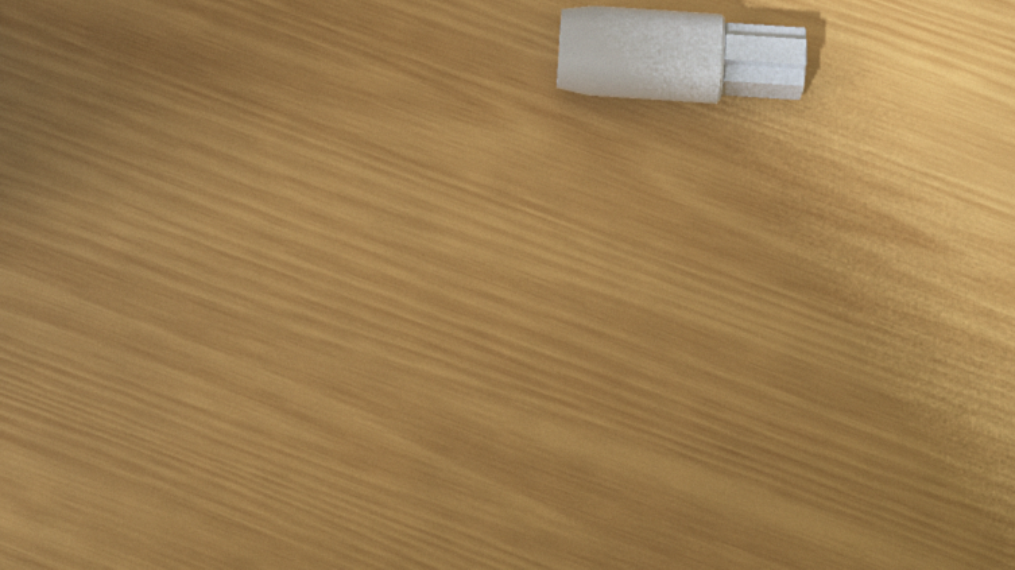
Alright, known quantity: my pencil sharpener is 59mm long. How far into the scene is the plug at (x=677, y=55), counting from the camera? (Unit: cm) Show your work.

Real size ~ 4.5 cm
Endpoints: (560, 48), (805, 64)
Apparent size = sqrt((805 - 560)**2 + (64 - 48)**2) = 246 px
Focal length ~ 2680 px
Distance from the camera = focal length * real size / apparent size = 2680 * 4.5 / 246 = 49.0 cm
